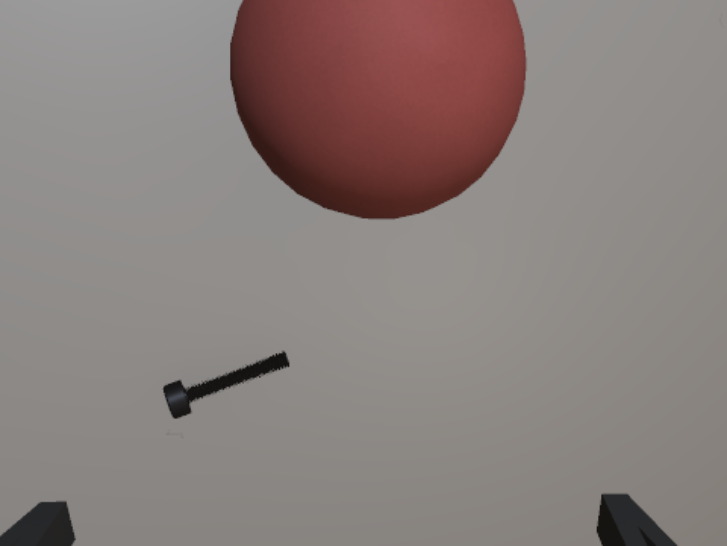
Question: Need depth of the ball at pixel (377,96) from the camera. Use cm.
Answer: 11.6cm

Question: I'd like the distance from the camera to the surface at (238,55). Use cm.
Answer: 13.1cm

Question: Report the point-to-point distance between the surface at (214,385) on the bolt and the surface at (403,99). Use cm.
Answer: 9.8cm

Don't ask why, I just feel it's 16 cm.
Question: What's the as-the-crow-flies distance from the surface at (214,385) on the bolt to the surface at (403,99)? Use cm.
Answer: 9.8cm

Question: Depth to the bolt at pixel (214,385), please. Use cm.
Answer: 17.5cm

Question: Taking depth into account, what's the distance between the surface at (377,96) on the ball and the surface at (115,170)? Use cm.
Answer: 8.1cm

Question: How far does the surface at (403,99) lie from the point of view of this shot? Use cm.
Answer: 11.6cm

